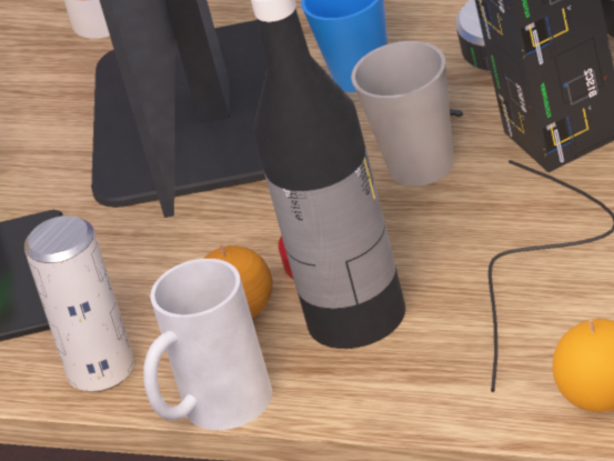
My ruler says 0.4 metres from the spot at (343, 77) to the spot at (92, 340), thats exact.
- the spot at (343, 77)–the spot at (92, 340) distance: 0.4 metres
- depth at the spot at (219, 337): 2.7 metres
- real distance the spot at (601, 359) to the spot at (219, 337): 0.3 metres
